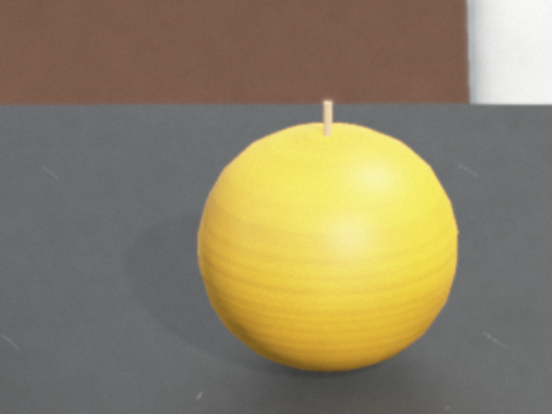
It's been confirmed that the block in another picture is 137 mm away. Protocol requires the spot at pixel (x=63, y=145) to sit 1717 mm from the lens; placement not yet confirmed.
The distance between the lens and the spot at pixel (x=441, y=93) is 4141 mm.
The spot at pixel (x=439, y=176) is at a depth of 1043 mm.
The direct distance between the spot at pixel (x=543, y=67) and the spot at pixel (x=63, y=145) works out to 368 mm.
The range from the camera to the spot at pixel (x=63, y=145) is 1076 mm.
